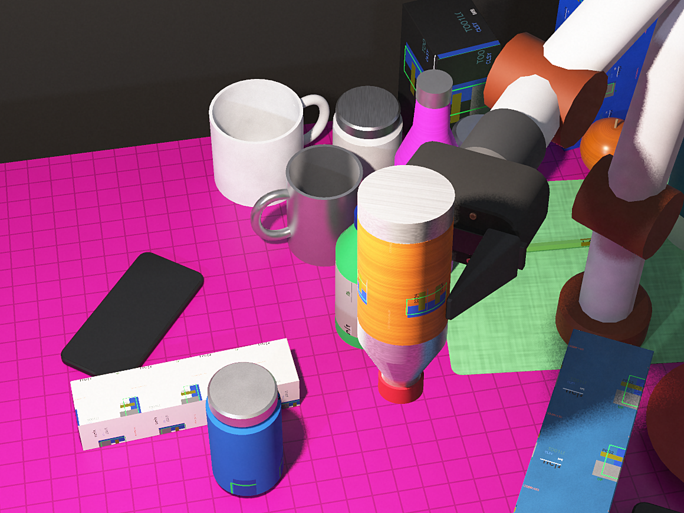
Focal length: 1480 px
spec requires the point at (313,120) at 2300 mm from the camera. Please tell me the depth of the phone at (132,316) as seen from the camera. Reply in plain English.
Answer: Maybe 1340 mm.
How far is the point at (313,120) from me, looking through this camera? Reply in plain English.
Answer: Somewhere near 1930 mm.
